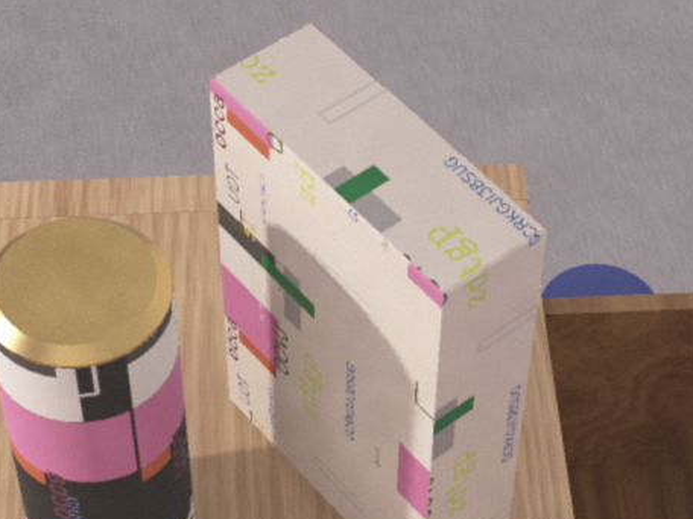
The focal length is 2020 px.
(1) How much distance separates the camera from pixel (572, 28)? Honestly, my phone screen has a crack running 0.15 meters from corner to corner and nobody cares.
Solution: 2.257 meters
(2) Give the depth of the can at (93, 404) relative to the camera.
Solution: 0.558 meters
